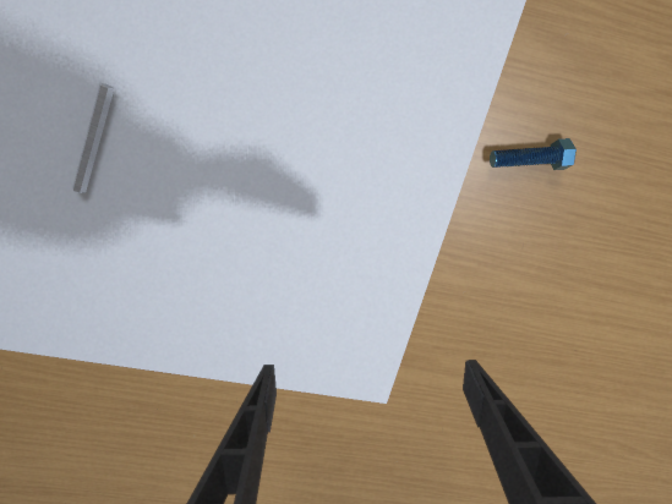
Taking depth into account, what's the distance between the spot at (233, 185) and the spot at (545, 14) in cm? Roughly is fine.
19 centimetres
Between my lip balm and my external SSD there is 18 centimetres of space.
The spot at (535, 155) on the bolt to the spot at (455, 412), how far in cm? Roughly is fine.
20 centimetres
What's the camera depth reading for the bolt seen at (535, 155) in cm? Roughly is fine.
25 centimetres
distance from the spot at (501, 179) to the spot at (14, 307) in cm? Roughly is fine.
32 centimetres
